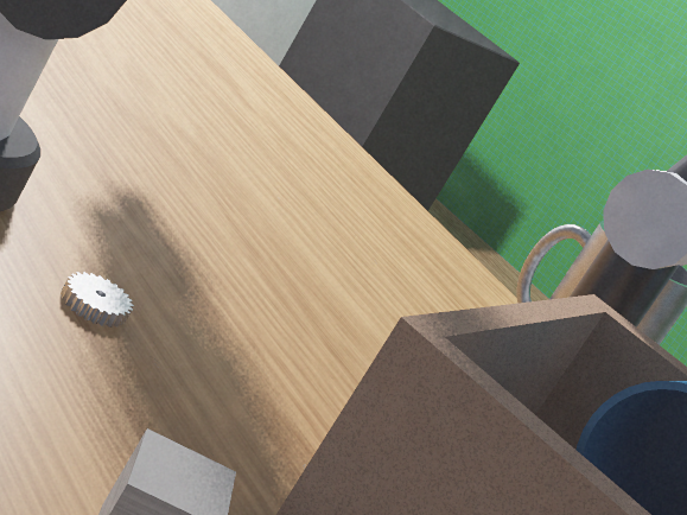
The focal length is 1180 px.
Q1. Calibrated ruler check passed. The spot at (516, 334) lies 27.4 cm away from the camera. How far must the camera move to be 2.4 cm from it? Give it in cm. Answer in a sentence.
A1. That comes to 25 cm.

